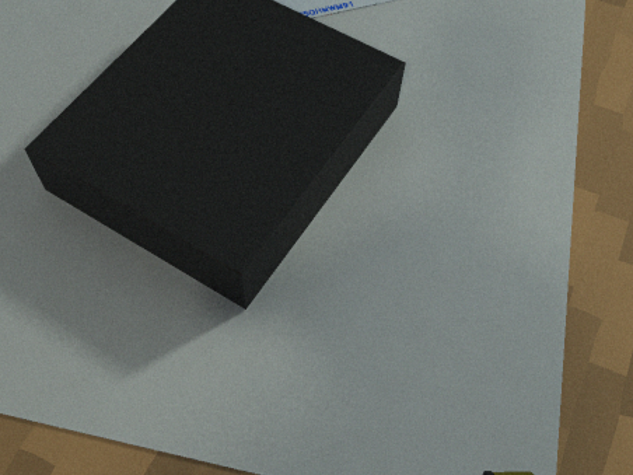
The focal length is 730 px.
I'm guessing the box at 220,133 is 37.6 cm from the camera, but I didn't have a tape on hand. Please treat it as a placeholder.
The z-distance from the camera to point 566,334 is 31.7 cm.
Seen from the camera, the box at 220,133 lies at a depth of 32.3 cm.
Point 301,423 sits 29.1 cm from the camera.
